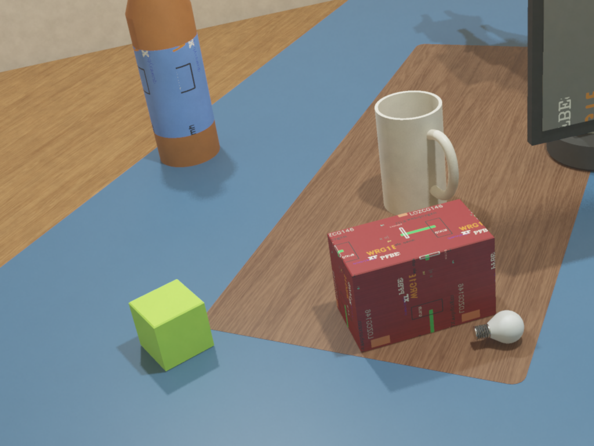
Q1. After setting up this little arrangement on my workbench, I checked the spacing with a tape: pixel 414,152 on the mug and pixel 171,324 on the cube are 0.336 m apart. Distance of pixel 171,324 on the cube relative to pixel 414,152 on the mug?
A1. The 3D distance between pixel 414,152 on the mug and pixel 171,324 on the cube comes to 0.336 m.

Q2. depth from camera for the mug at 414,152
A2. The mug at 414,152 is at a depth of 0.984 m.

